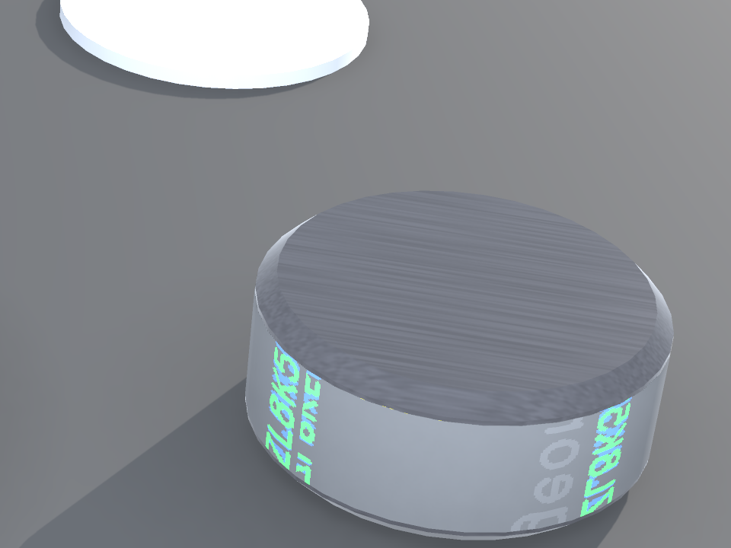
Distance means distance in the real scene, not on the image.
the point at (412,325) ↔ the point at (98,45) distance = 20 centimeters
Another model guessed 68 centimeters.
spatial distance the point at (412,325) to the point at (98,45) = 20 centimeters
